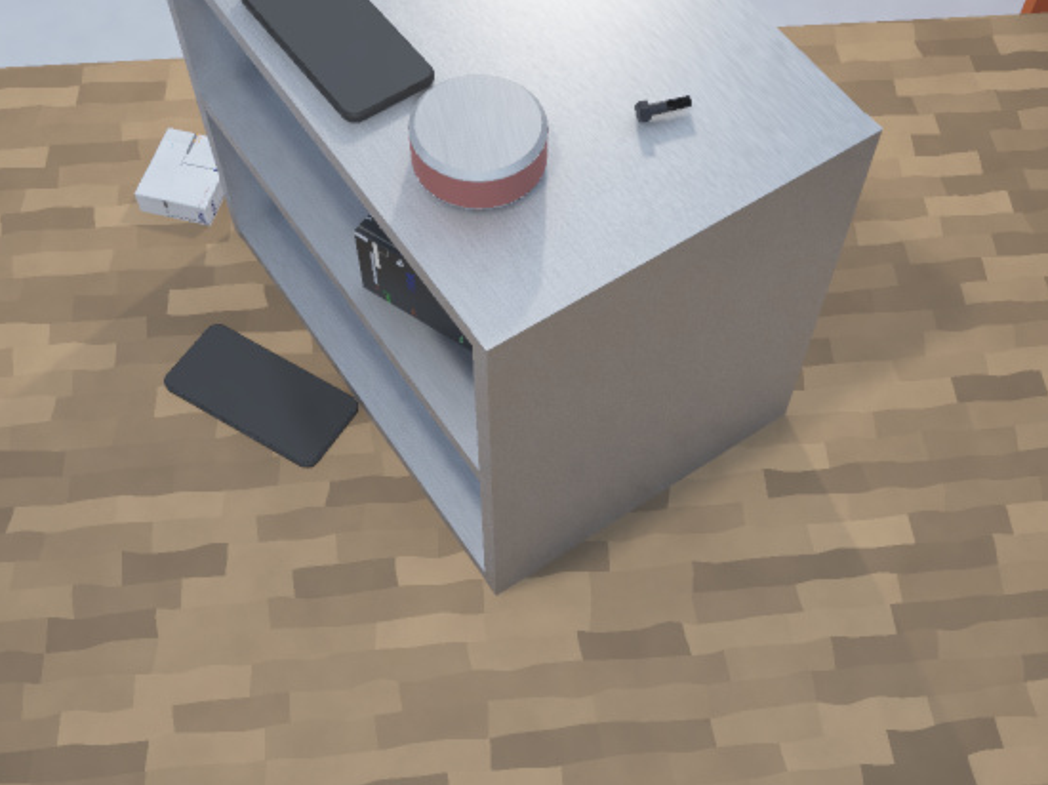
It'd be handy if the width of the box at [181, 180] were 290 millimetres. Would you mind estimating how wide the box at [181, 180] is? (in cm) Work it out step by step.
Distance ≈ 127.6 cm
Edges: (147, 167), (219, 183)
Size in the image = √((219 − 147)² + (183 − 167)²) = 74 px
Focal length ≈ 1360 px
True size = distance × size in the image / focal length = 127.6 × 74 / 1360 = 6.9 cm
